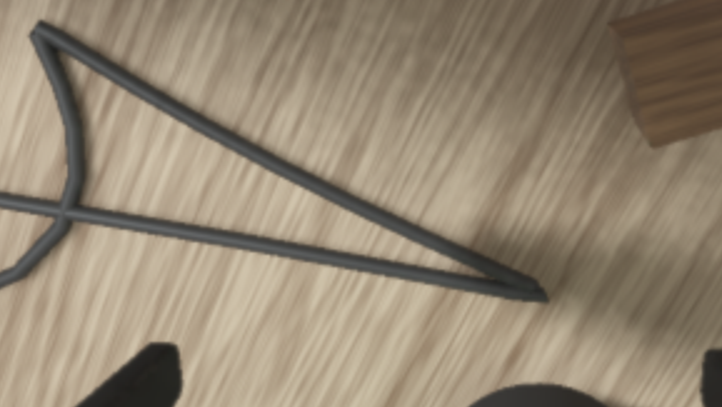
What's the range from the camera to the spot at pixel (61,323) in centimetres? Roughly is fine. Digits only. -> 26
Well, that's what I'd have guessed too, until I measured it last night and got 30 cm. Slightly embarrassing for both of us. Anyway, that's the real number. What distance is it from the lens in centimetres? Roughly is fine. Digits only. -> 30
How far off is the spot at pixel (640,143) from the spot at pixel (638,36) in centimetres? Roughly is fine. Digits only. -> 5
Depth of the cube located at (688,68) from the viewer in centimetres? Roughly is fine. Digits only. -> 21
